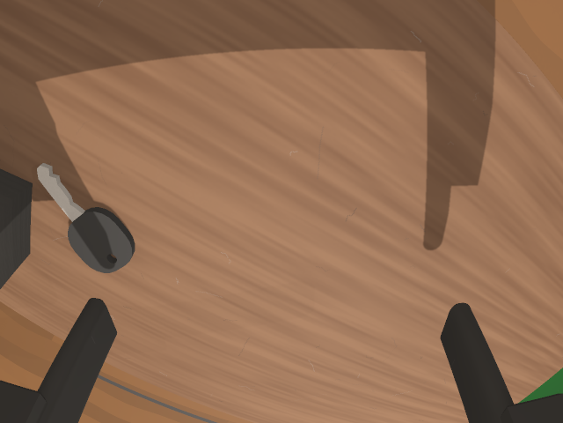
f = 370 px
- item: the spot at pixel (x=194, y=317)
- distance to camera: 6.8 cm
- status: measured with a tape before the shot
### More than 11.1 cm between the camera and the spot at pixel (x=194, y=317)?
No.

